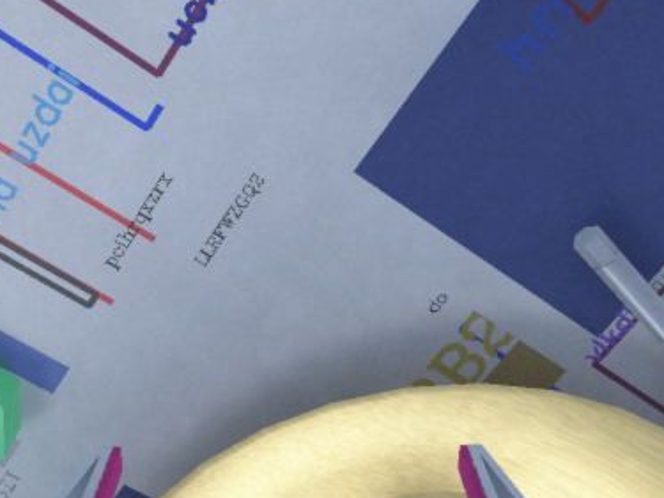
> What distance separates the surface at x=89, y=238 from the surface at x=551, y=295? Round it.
roughly 6 inches
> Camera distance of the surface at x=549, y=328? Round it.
roughly 10 inches
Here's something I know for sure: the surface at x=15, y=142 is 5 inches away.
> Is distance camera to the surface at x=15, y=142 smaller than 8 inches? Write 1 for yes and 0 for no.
1
